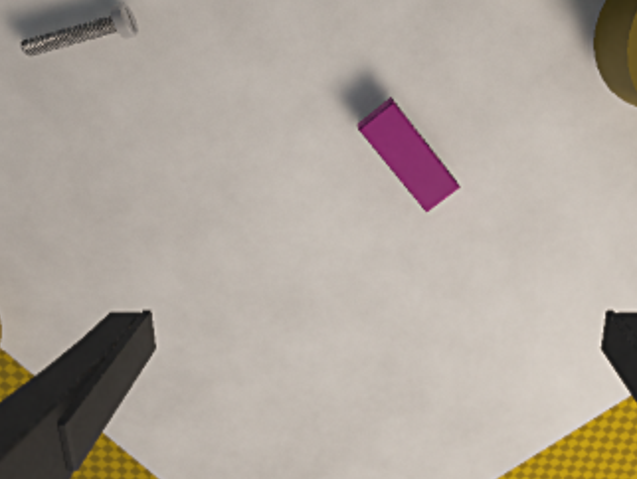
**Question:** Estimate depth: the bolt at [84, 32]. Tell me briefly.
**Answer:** The camera is separated from the bolt at [84, 32] by 35.3 centimetres.

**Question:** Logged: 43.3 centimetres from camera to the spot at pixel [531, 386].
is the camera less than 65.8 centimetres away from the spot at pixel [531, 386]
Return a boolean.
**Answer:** True

